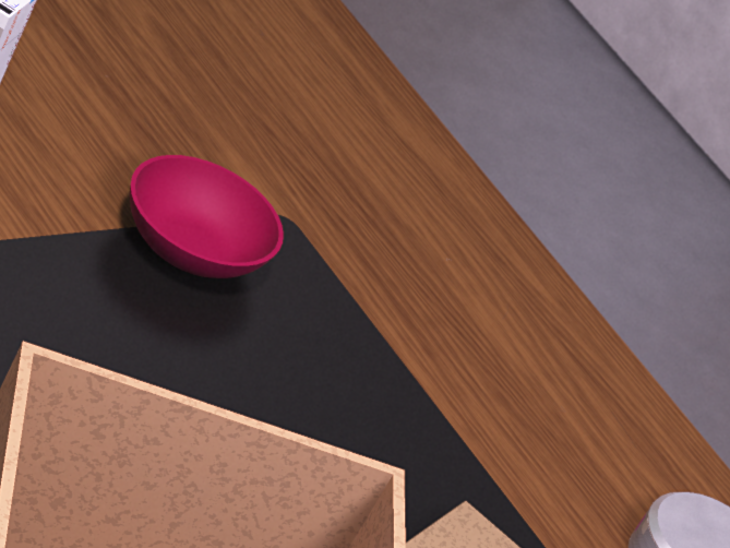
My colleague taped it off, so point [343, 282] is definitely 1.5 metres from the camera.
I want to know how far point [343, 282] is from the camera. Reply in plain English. It's 1.5 metres away.
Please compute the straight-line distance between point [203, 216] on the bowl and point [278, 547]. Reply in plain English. 0.34 metres
